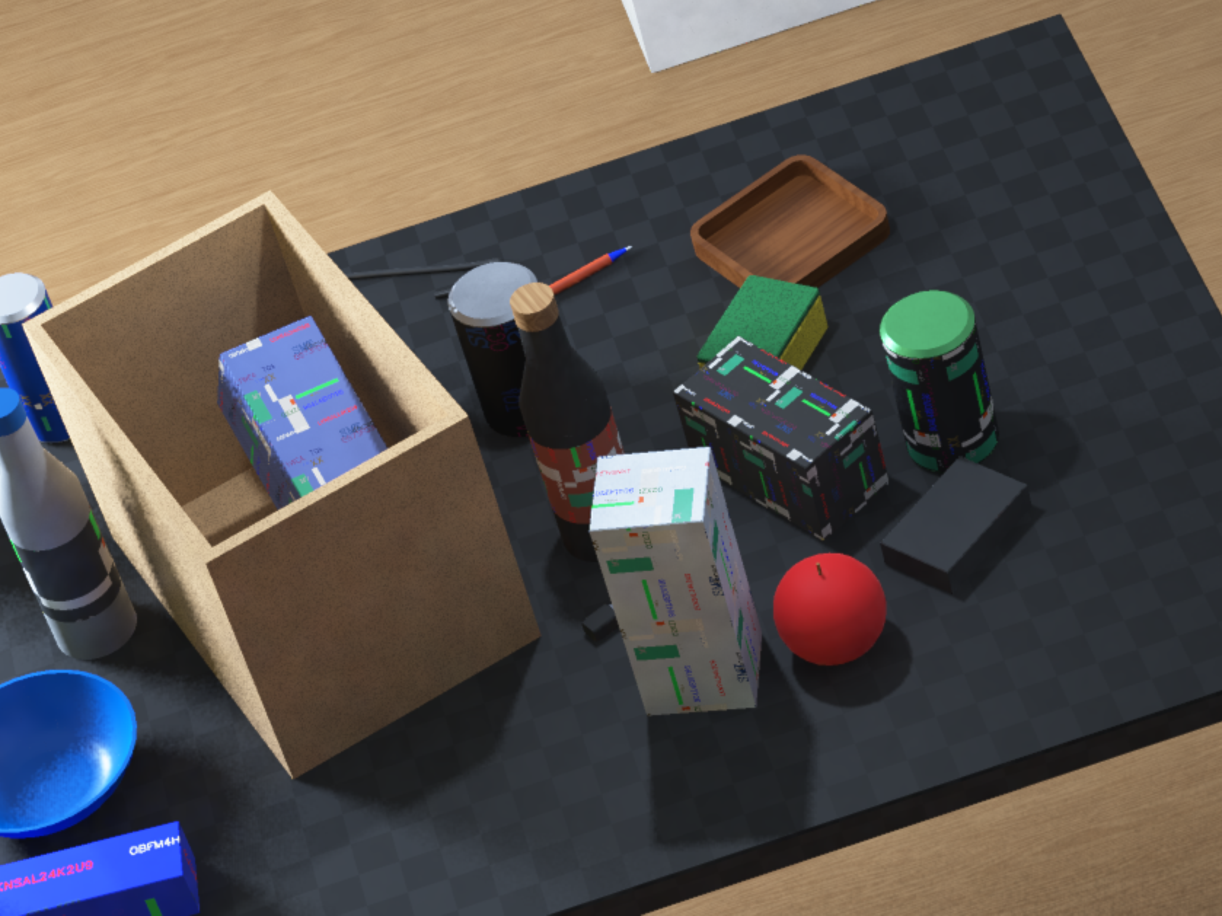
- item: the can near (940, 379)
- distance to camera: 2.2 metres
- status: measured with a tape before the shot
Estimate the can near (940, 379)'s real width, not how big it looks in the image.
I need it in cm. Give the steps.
Depth ≈ 220.0 cm (given)
Endpoints: (892, 390), (985, 370)
Span in pixels = √((985 - 892)² + (390 - 370)²) = 95 px
Focal length ≈ 4350 px
Real span = depth · span in pixels / focal length = 220.0 · 95 / 4350 = 4.8 cm
